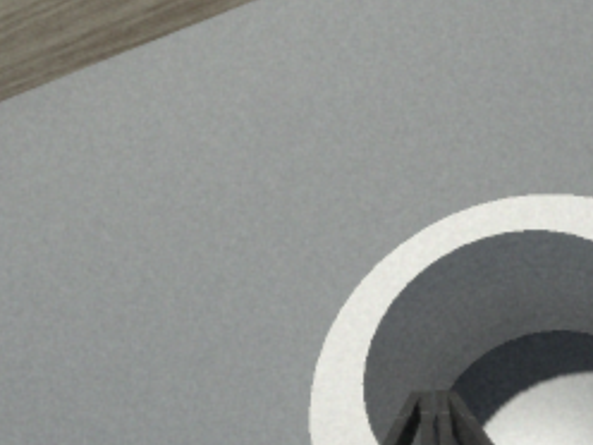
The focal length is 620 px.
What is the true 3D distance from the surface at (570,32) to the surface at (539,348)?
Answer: Approximately 0.207 m.
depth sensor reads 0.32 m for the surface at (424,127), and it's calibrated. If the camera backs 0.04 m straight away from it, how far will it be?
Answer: 0.36 m.
